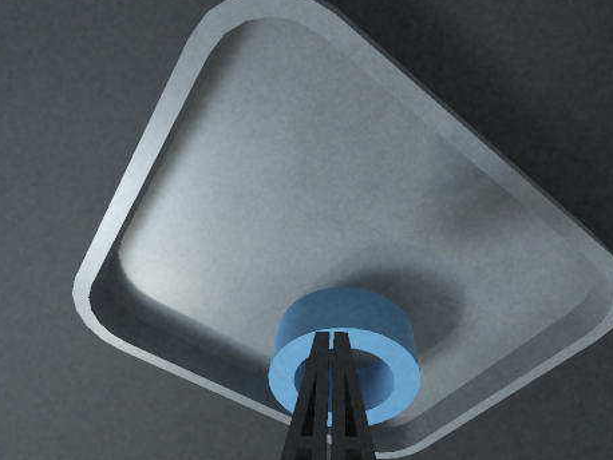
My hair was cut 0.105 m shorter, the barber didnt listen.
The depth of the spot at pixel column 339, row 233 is 0.123 m.
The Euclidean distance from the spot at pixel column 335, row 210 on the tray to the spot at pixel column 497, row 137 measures 0.047 m.
